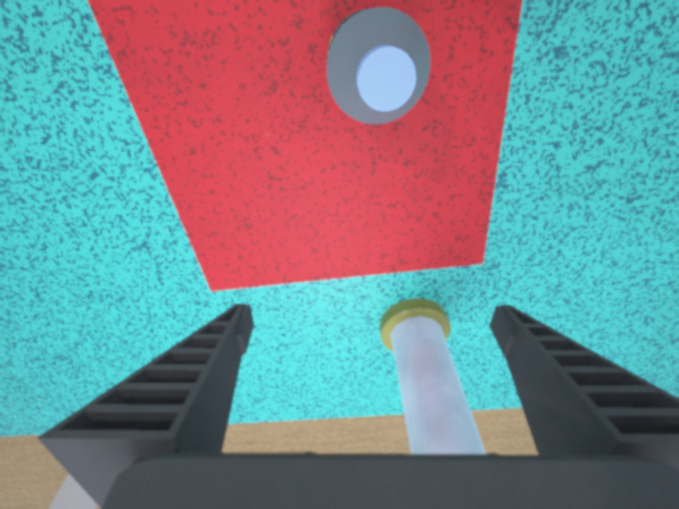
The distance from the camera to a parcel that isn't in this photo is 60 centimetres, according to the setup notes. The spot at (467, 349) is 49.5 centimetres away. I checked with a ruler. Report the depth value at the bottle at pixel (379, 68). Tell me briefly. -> It's 17.6 centimetres away.
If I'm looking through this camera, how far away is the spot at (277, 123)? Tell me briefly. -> 31.5 centimetres.
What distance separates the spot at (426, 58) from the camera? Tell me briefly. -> It's 20.5 centimetres away.
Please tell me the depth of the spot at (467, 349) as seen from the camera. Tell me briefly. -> I'll go with the given 49.5 centimetres.
